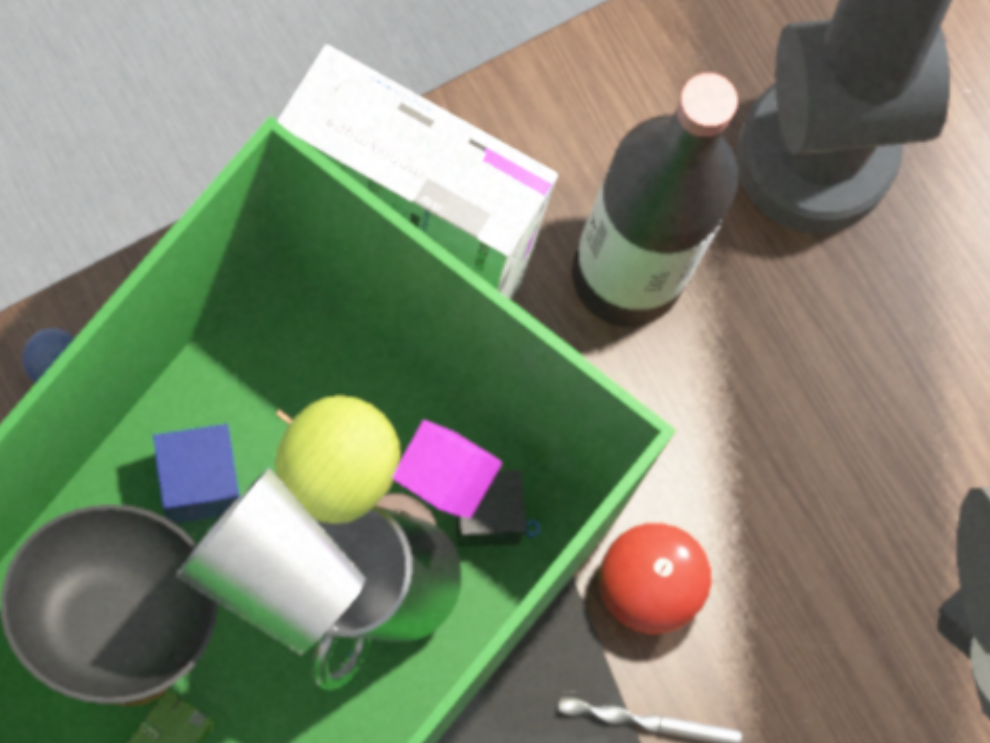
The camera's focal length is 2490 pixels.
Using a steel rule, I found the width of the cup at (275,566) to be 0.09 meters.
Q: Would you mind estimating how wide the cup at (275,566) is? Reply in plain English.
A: According to the information above, 0.09 meters.
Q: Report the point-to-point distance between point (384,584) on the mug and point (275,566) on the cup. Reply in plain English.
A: 0.22 meters
